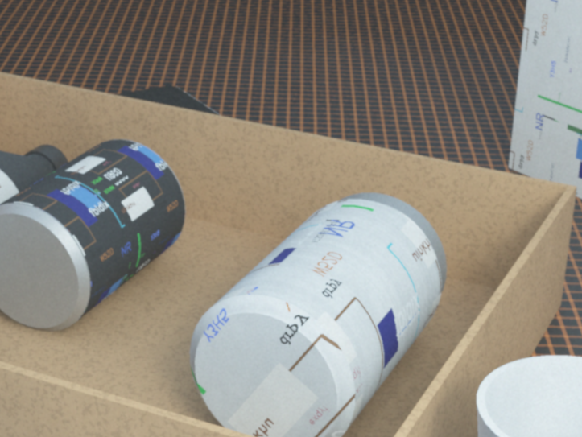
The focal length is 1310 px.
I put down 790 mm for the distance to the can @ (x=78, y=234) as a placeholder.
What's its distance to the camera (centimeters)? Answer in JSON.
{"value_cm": 67.6}

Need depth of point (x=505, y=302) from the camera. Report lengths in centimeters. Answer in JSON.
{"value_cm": 61.8}

